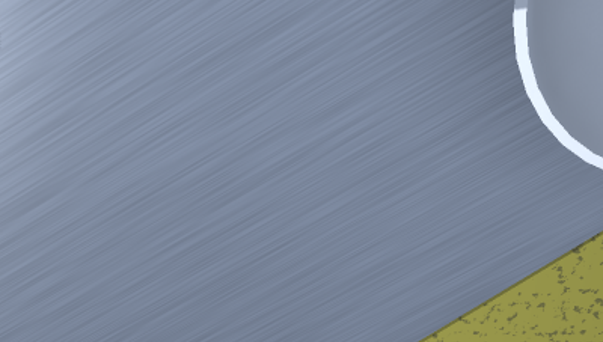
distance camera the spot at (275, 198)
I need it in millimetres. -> 231
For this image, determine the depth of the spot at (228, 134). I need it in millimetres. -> 218
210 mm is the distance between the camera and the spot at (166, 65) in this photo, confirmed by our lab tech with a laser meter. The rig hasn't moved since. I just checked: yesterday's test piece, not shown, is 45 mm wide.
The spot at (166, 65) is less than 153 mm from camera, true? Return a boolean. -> false
